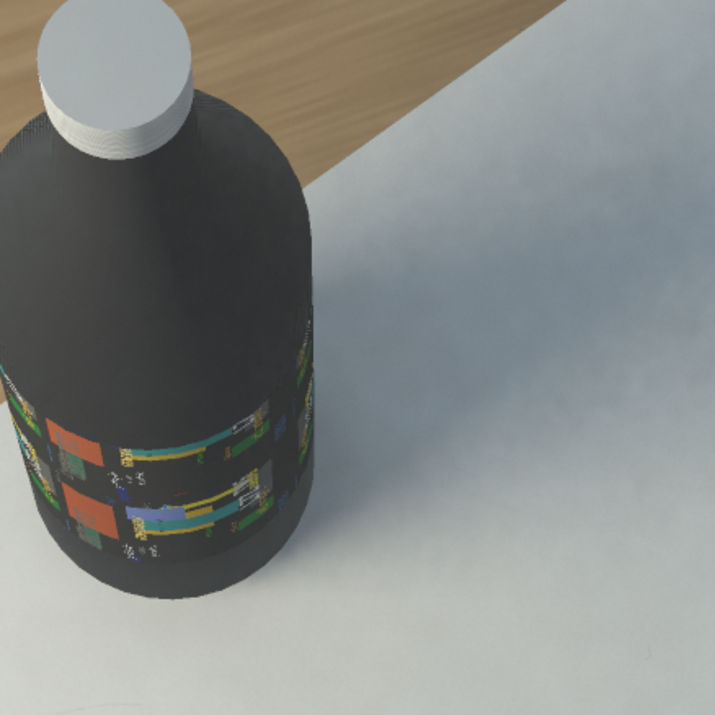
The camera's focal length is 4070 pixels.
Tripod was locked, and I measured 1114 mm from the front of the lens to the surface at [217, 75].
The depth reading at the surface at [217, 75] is 1114 mm.
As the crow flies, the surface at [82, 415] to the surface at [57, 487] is 89 mm.
